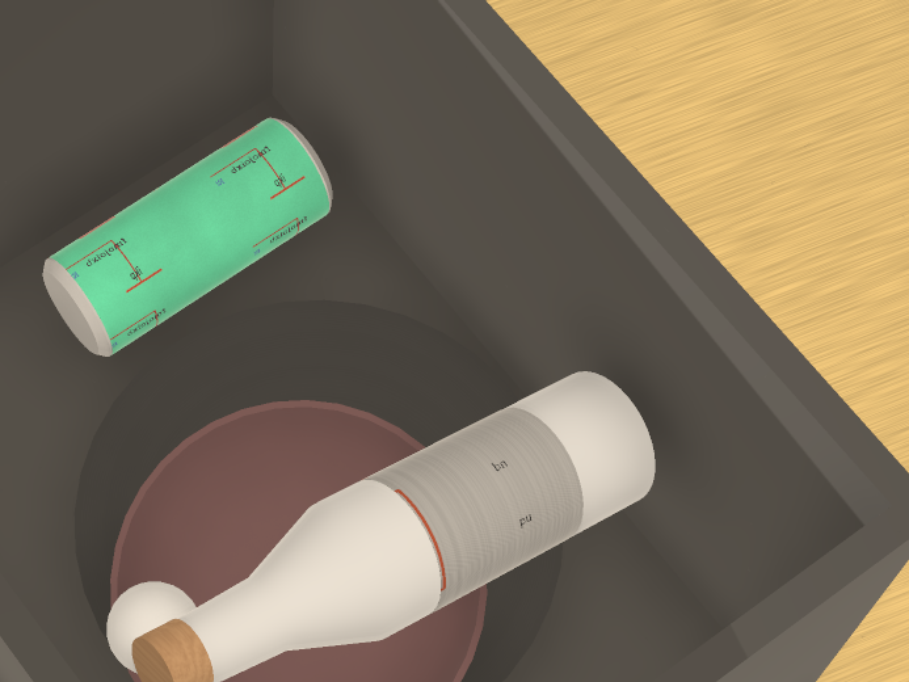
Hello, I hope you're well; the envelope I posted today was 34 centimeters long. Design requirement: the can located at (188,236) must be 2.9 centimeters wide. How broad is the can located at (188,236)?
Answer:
around 5.1 centimeters
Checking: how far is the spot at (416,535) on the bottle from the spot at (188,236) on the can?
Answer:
around 22.9 centimeters
